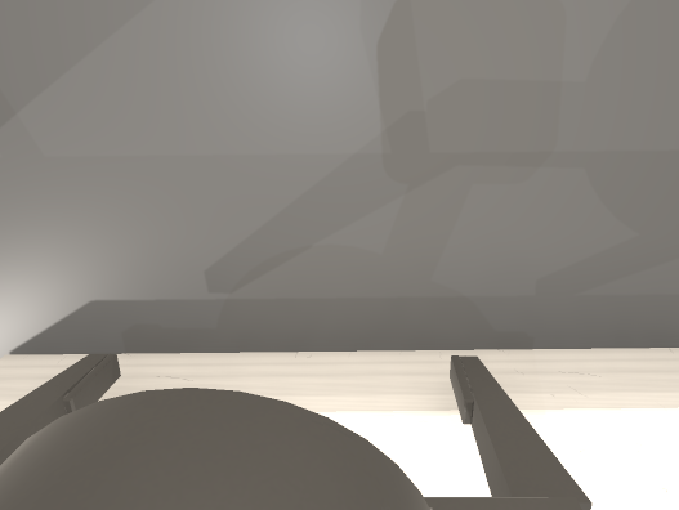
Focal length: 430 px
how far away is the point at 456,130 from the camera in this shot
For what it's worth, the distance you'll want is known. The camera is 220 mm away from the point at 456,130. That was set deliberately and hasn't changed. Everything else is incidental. 220 mm
